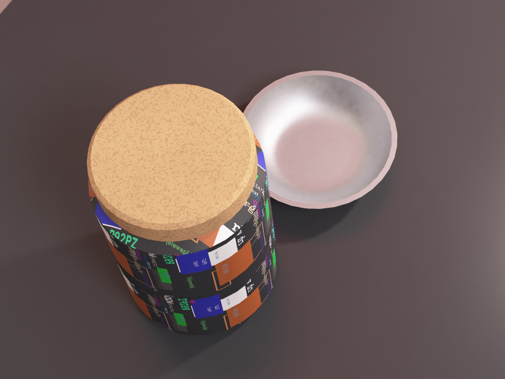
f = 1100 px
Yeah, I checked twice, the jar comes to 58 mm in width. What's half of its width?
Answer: 29 mm
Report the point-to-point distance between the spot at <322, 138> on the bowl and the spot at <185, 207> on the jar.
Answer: 125 mm
